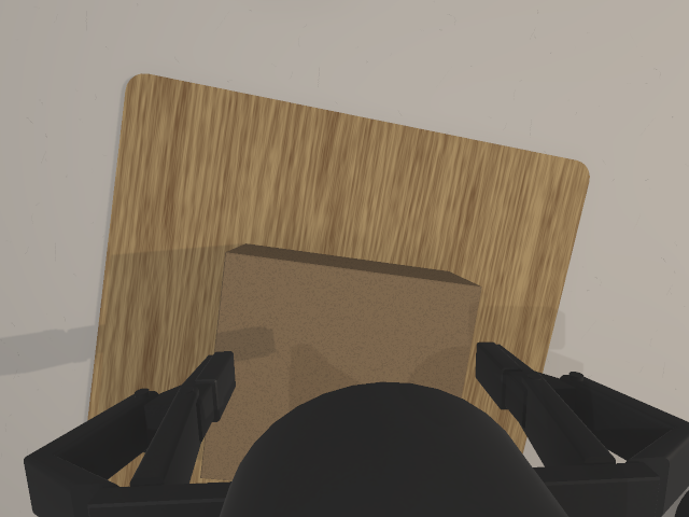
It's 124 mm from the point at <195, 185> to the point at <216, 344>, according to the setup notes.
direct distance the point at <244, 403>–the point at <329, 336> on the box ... 69 mm
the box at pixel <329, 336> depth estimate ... 245 mm
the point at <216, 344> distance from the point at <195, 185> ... 124 mm
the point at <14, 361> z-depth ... 305 mm
